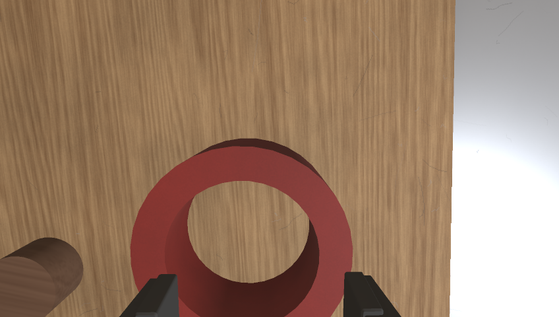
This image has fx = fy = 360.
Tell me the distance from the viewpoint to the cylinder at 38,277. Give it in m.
About 0.194 m
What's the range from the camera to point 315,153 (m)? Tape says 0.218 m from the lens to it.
0.218 m
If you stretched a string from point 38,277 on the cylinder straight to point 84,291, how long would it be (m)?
About 0.038 m
